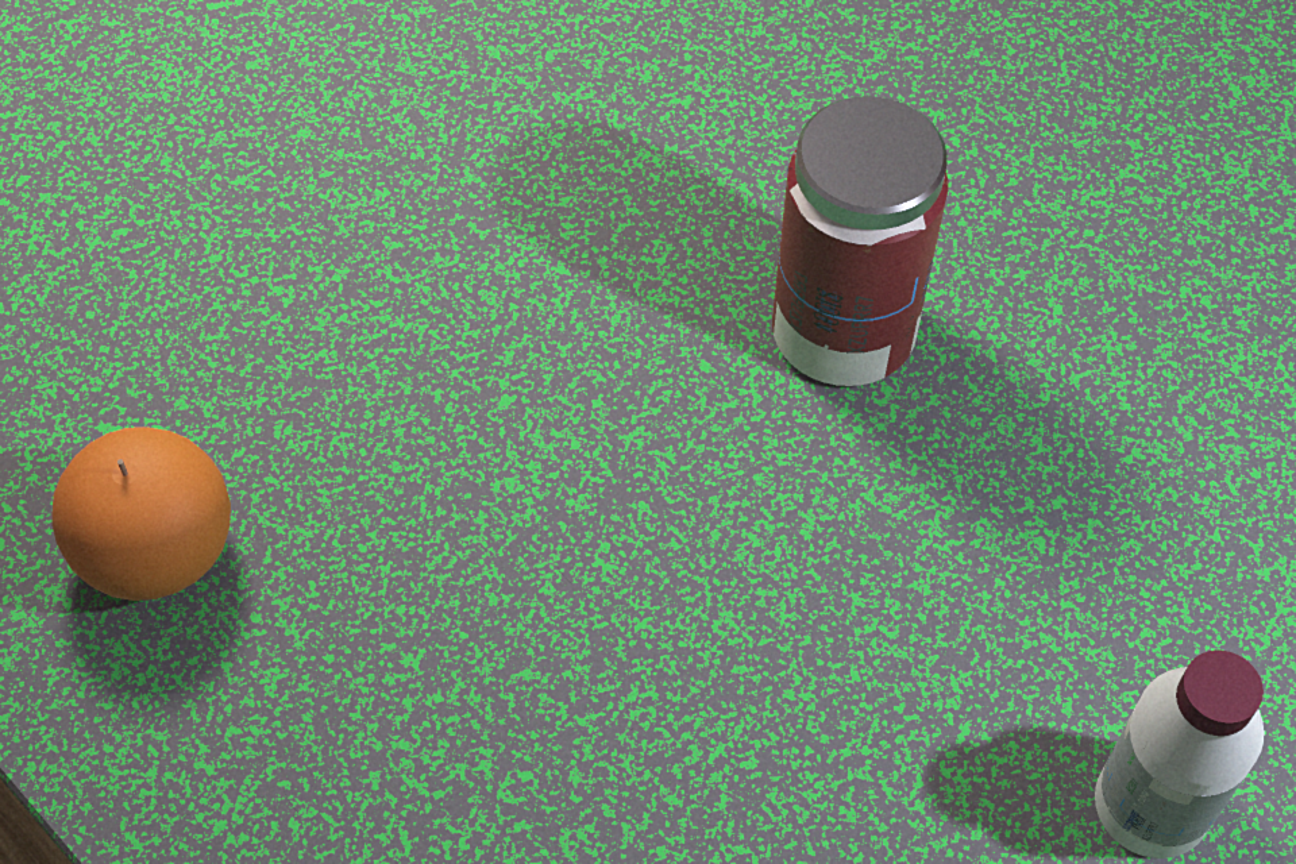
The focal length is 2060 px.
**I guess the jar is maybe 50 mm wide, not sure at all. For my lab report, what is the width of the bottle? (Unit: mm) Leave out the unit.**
49

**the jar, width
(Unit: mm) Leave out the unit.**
68

